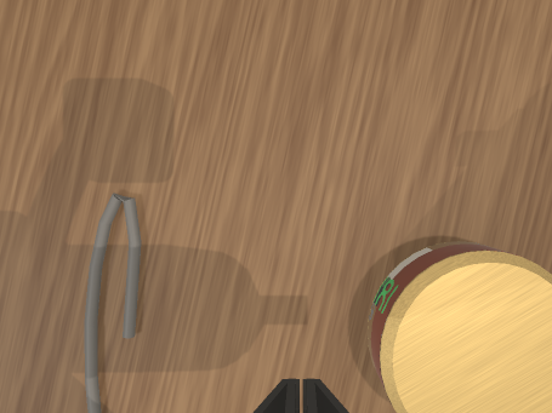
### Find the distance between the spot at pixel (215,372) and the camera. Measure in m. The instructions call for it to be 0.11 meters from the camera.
roughly 0.197 meters

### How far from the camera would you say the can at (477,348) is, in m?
roughly 0.156 meters

